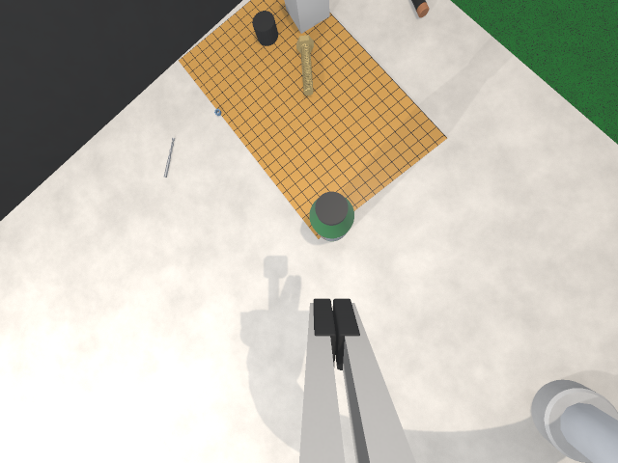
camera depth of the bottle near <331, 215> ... 8.3 inches.
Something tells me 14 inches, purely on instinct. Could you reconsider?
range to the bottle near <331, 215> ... 8.3 inches.
